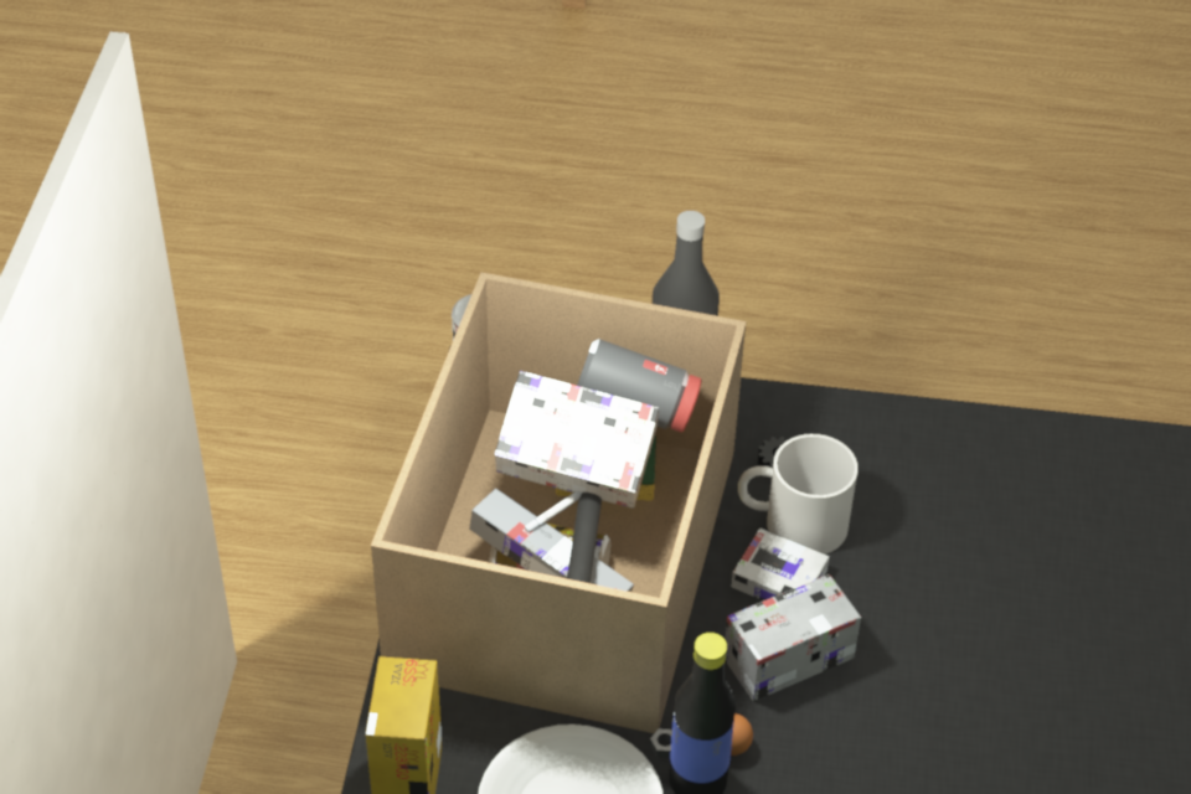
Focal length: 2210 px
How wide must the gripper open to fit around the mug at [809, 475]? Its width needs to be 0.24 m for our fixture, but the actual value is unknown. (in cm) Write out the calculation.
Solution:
Distance ≈ 242.8 cm
Edges: (755, 466), (851, 505)
Apparent size = √((851 - 755)² + (505 - 466)²) = 104 px
Physical size = distance · apparent size / focal length = 242.8 · 104 / 2210 = 11.4 cm
